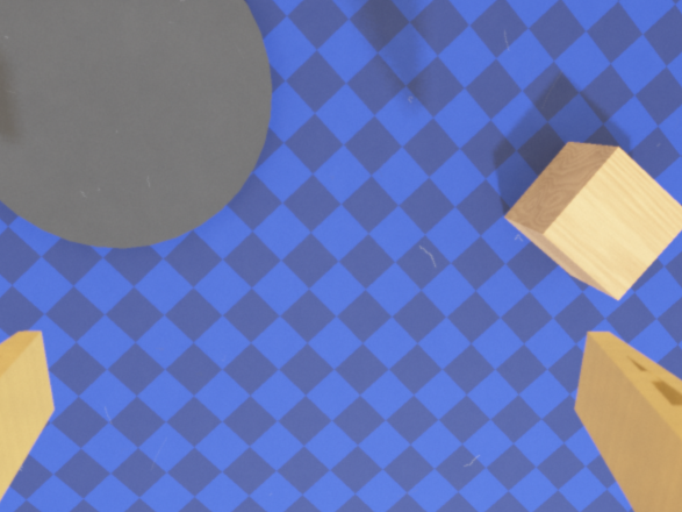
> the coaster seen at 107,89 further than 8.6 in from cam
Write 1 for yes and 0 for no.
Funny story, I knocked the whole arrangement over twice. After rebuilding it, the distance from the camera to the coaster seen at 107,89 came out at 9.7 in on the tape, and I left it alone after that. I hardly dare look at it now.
1.
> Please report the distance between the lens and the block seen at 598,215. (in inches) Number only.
9.5
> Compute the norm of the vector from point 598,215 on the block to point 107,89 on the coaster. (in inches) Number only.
7.2
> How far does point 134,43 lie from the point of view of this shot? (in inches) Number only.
9.6
